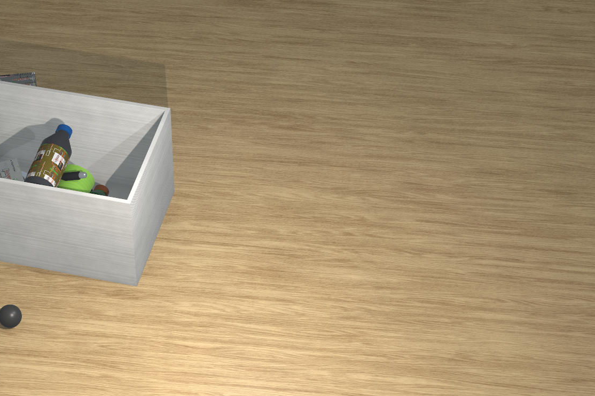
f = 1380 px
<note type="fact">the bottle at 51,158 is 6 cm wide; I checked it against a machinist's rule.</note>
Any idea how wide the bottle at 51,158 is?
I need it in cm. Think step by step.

Real size ≈ 6.0 cm, as given
There's nothing to calculate: the width is 6.0 cm.
